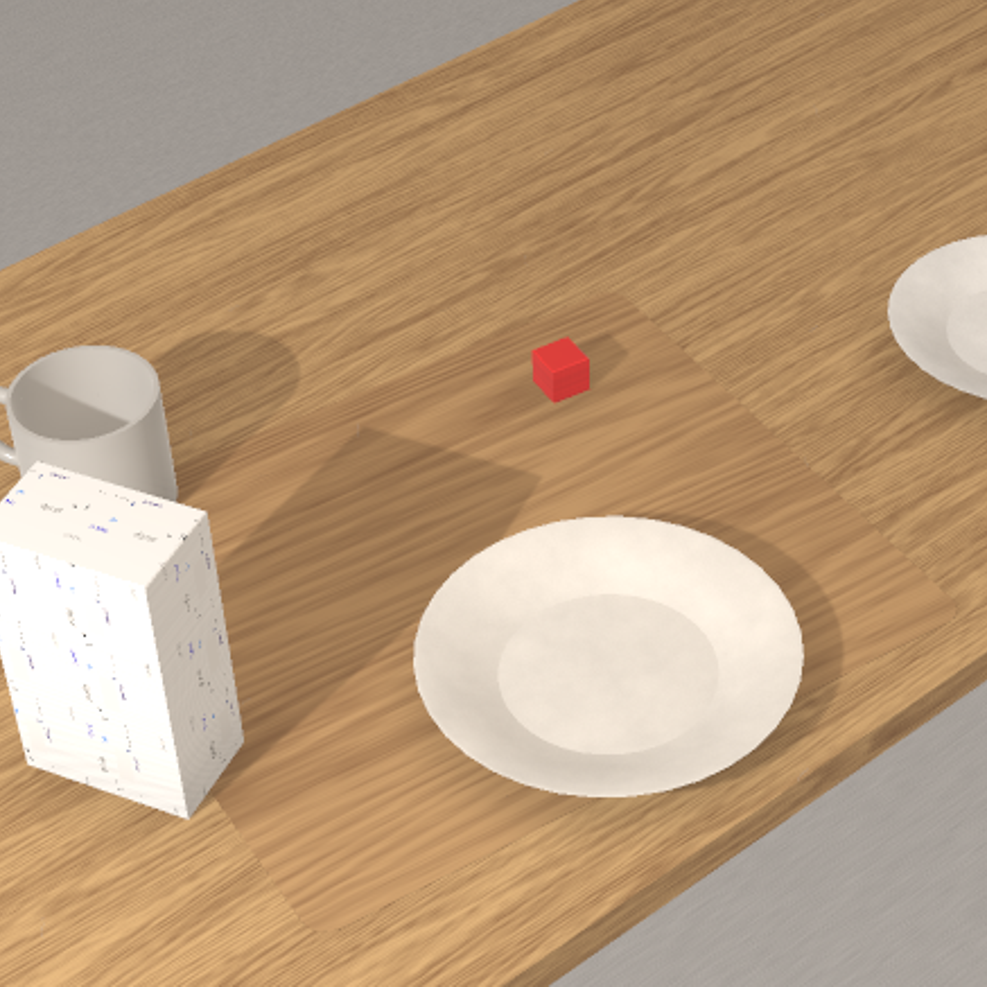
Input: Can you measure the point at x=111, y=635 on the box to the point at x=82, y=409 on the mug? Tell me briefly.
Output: Somewhere around 0.31 m.
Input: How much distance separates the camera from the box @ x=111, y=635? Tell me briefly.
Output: 1.27 m or so.
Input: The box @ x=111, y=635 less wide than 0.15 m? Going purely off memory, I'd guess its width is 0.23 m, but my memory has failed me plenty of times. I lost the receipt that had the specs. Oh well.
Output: Yes.
